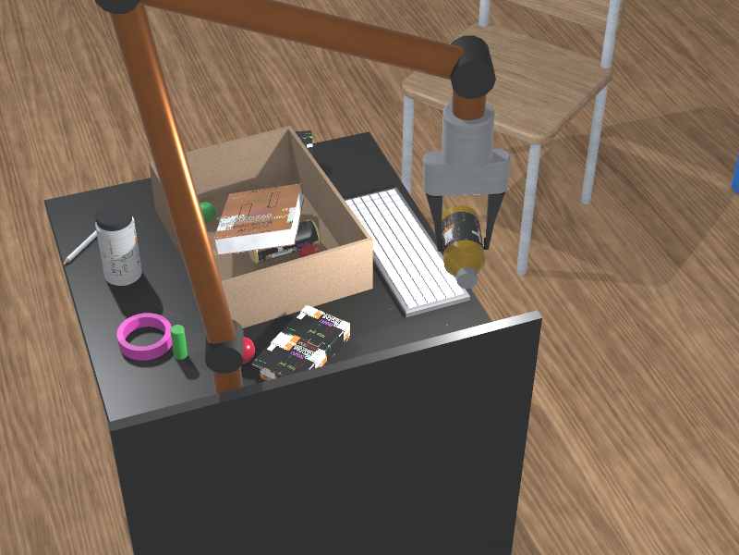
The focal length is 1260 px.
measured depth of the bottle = 1.85 m
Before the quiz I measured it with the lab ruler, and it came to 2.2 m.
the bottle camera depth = 2.2 m
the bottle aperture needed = 0.07 m
